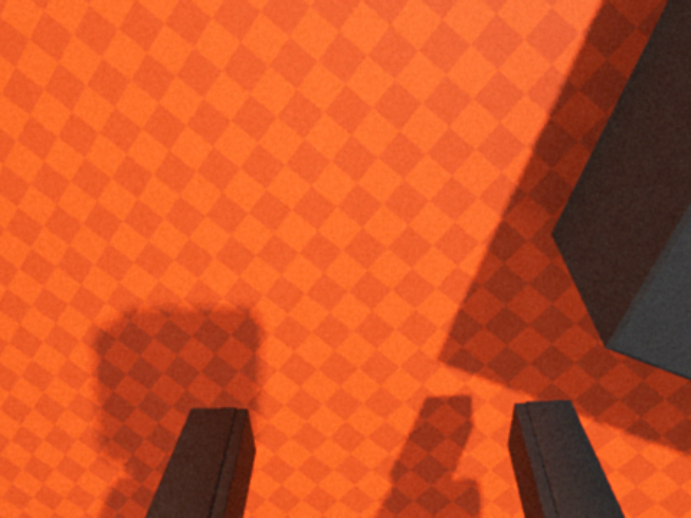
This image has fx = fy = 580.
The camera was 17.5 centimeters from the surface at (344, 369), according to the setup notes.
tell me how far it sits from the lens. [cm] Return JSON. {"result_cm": 17.5}
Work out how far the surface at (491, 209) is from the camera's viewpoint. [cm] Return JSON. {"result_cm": 15}
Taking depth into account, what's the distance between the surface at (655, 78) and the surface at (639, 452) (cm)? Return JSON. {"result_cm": 11}
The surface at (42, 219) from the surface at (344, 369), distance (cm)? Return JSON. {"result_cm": 9.8}
